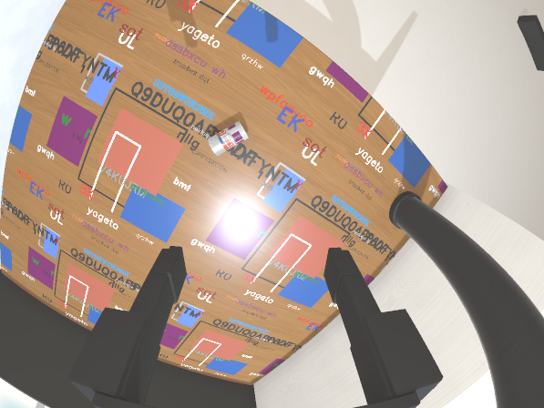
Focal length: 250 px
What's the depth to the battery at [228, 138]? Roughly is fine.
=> 39 cm
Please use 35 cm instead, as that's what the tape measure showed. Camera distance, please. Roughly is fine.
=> 35 cm
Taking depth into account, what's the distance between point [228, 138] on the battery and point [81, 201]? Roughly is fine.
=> 30 cm
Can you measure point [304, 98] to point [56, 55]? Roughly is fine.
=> 44 cm
